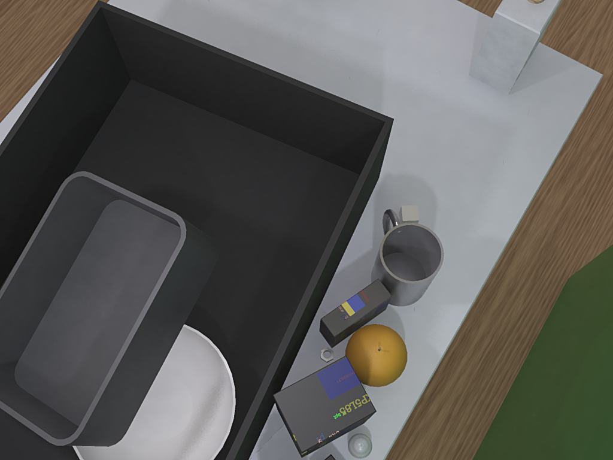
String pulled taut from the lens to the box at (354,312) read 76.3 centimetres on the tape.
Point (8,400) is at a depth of 68.7 centimetres.
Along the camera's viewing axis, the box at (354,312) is 76.3 centimetres out.
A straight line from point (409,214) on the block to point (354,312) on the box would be 15.9 centimetres long.
